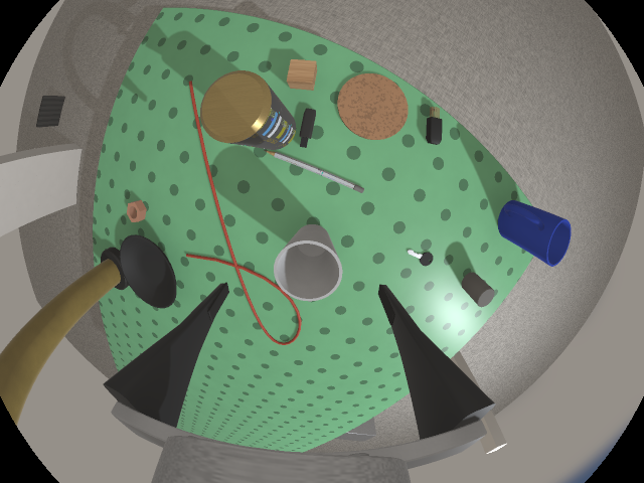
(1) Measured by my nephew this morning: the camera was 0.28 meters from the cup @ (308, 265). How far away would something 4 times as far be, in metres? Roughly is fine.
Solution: 1.12 meters
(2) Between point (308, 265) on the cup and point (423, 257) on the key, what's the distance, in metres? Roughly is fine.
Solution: 0.17 meters
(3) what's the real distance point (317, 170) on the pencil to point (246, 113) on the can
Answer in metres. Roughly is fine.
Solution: 0.14 meters
